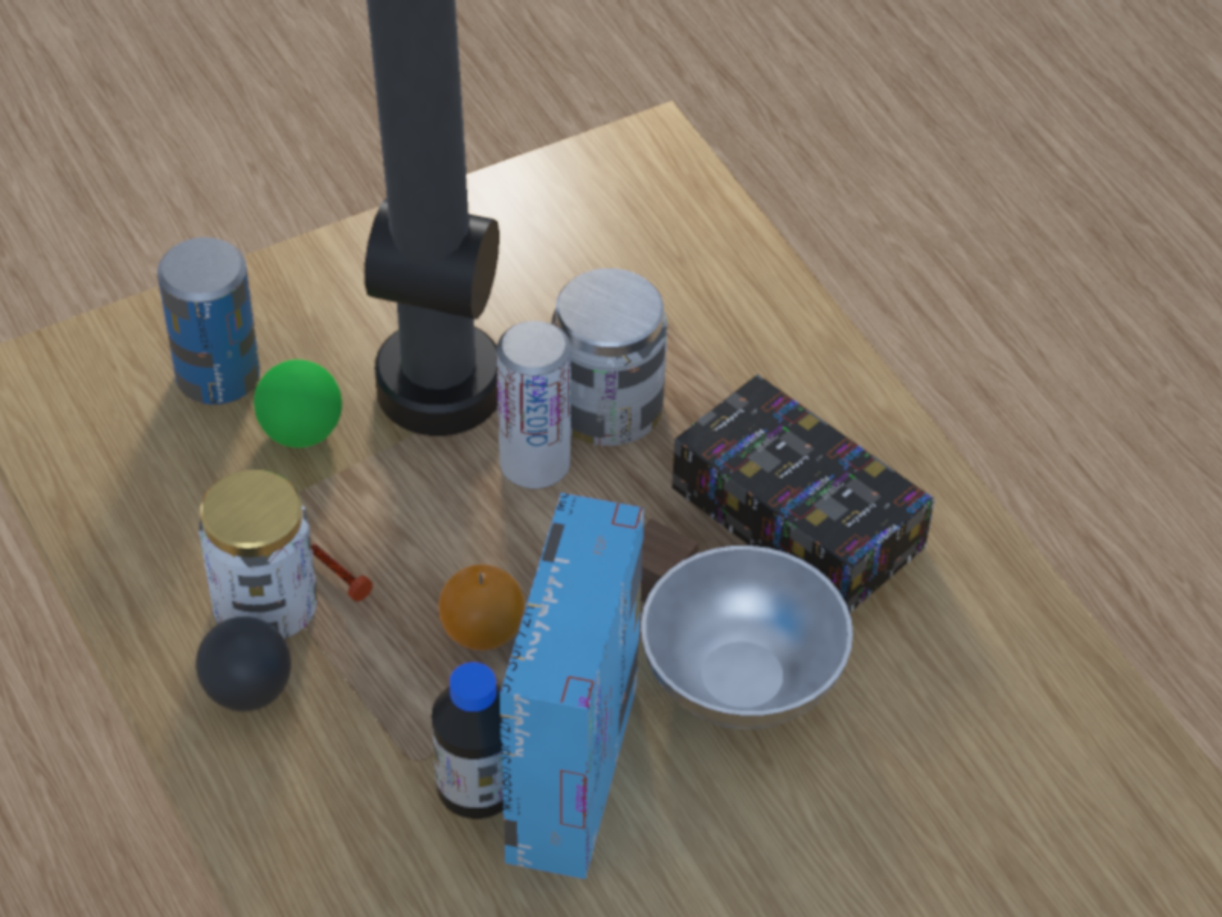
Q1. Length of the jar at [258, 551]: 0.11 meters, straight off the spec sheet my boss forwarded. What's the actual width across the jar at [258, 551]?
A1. 0.07 meters wide.

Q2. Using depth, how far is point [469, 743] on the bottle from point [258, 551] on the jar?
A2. I get 0.21 meters.

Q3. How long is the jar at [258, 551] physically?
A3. 0.11 meters end to end.

